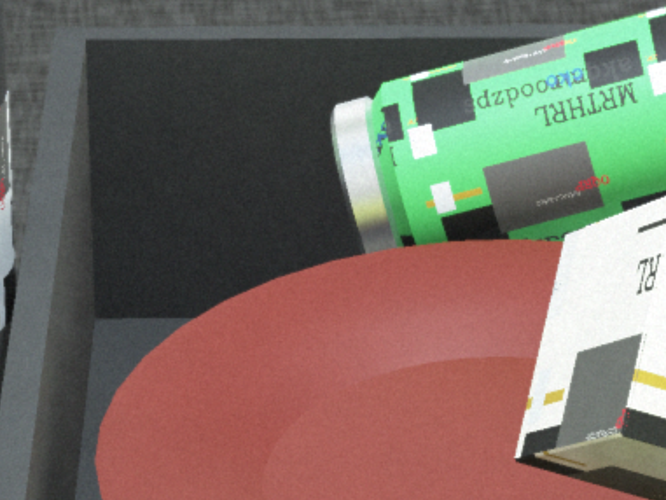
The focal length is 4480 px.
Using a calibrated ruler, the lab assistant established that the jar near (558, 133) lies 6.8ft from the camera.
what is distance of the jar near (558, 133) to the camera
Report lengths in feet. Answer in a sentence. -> The jar near (558, 133) has a depth from the camera of 6.8ft.
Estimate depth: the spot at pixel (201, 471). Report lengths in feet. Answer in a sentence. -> The z-distance from the camera to the spot at pixel (201, 471) is 6.3ft.
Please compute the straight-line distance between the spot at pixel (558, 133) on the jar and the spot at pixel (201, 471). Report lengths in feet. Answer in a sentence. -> The segment joining the spot at pixel (558, 133) on the jar and the spot at pixel (201, 471) has a length of 0.9ft.
